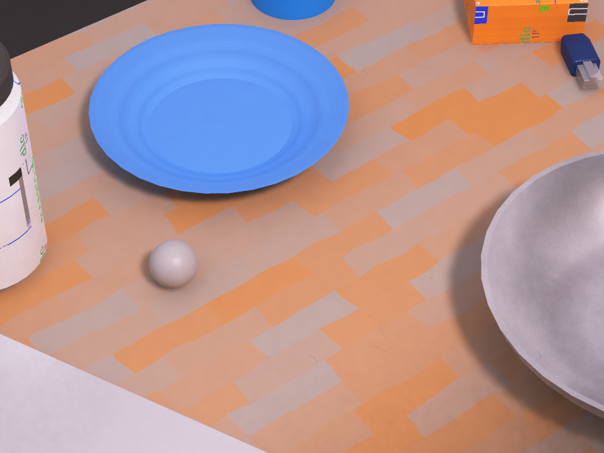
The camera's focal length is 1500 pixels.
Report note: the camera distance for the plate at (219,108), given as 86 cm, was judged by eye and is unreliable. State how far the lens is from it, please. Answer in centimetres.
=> 87.5 cm
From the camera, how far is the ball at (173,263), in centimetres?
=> 76.3 cm
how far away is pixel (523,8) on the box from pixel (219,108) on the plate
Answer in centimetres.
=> 19.4 cm
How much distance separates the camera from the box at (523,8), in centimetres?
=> 90.5 cm
